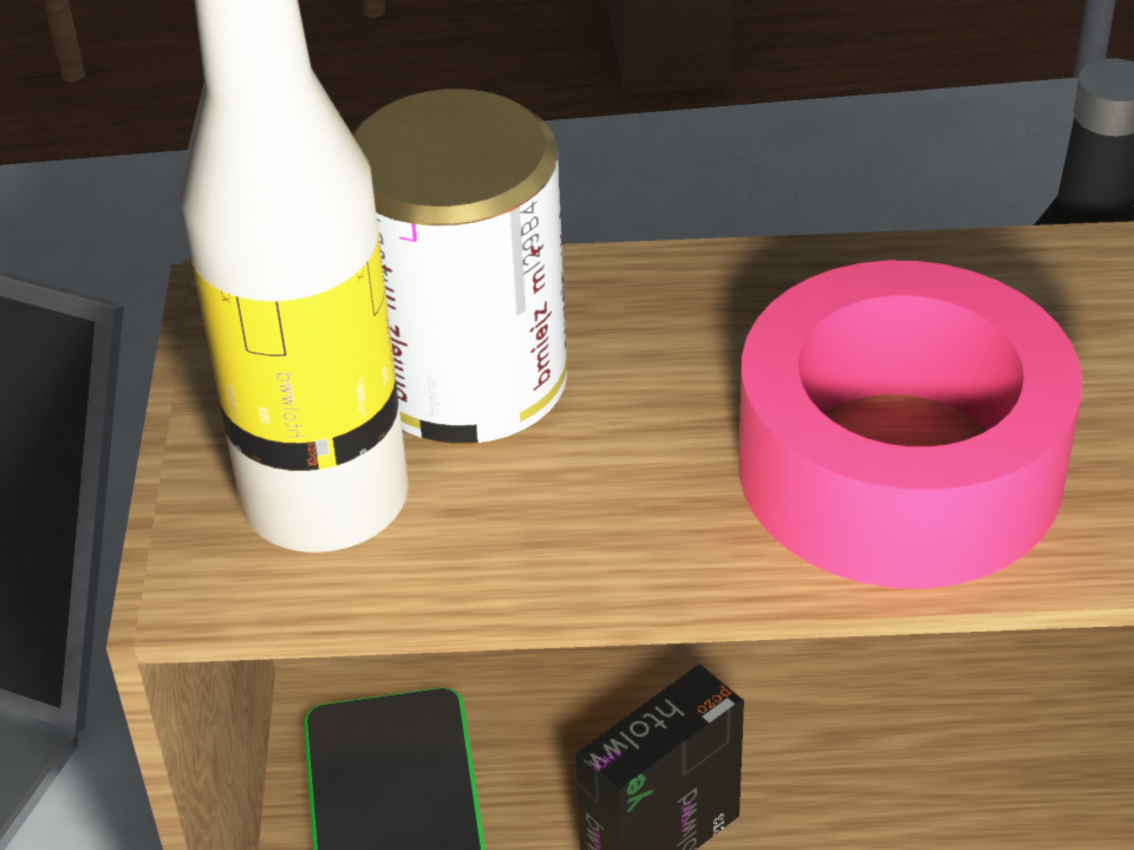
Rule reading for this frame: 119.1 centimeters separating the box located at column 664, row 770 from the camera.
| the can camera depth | 95.3 centimeters |
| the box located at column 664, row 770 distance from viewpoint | 119.1 centimeters |
